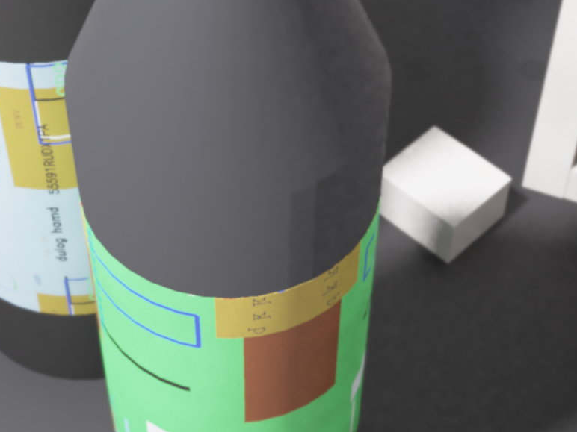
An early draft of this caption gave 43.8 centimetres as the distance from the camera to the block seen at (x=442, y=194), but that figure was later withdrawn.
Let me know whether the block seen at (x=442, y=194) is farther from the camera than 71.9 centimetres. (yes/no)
No
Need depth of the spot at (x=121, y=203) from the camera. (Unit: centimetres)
31.6 centimetres
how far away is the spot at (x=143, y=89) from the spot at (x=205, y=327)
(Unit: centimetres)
7 centimetres
